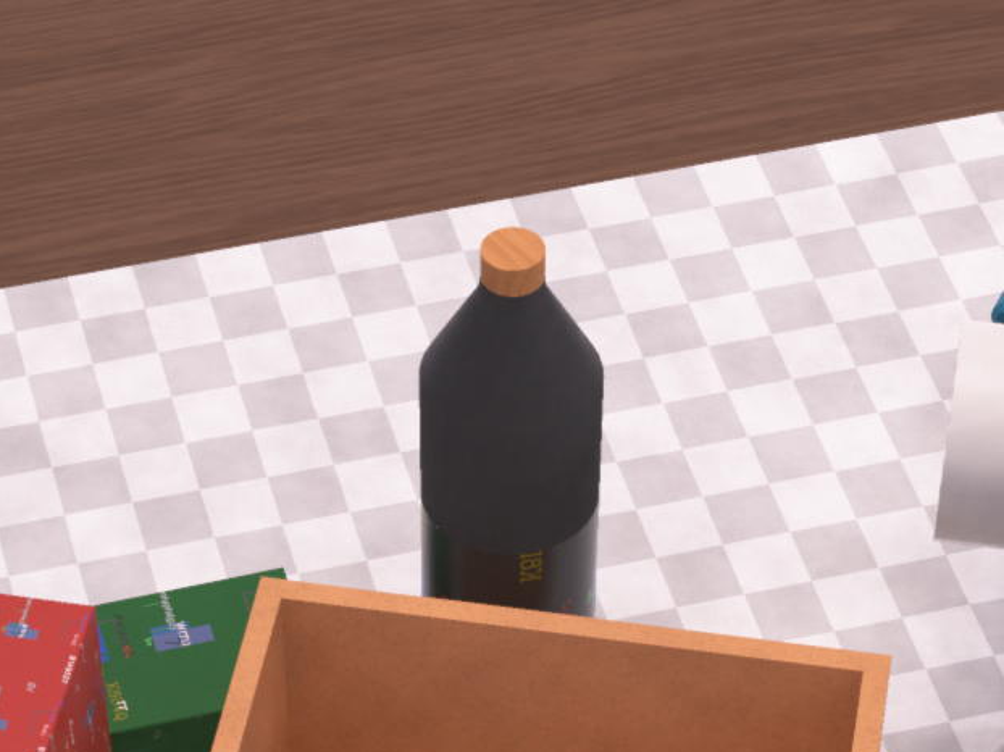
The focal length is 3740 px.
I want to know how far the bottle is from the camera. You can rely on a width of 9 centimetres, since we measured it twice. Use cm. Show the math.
Actual size ≈ 9.0 cm (given)
Opposite edges: (420, 417), (601, 424)
Apparent size = √((601 − 420)² + (424 − 417)²) = 181 px
Depth = focal length × actual size / apparent size = 3740 × 9.0 / 181 = 186.0 cm
